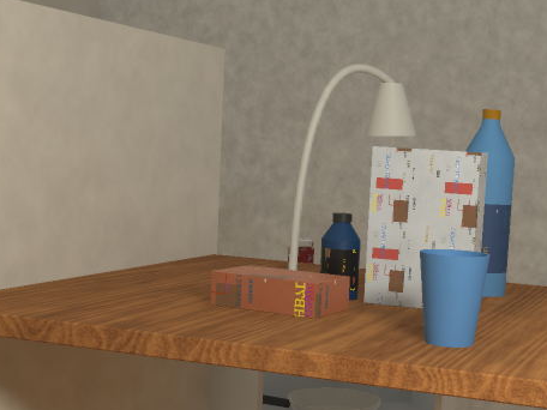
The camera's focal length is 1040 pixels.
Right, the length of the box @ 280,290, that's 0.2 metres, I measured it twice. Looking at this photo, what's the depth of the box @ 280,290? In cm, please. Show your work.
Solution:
Real span = 20.0 cm (your figure)
Edge pixels: (211, 283), (348, 299)
Span in the image = sqrt((348 - 211)^2 + (299 - 283)^2) = 138 px
Distance = focal length * real span / span in the image = 1040 * 20.0 / 138 = 150.7 cm
